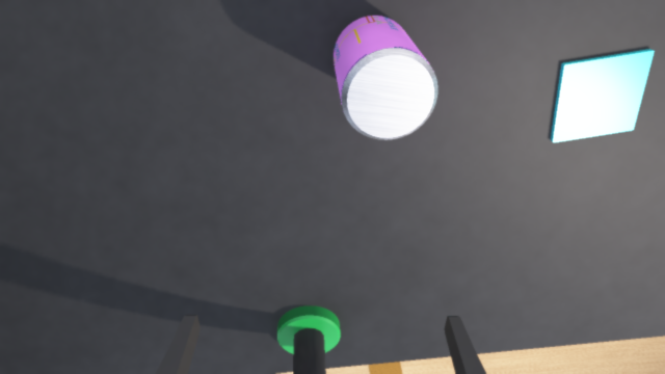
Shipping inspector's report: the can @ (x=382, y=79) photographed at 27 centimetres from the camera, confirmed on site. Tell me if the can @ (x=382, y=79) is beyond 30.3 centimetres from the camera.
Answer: no
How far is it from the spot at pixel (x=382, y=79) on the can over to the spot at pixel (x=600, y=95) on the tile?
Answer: 23 centimetres
